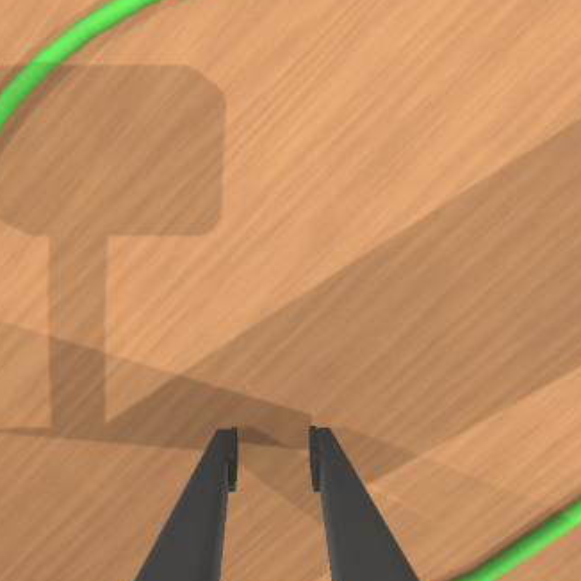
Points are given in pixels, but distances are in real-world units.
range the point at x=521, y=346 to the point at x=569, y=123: 6.4cm
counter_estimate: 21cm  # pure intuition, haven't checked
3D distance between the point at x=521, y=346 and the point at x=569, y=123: 6.4cm
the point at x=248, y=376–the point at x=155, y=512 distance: 5.7cm
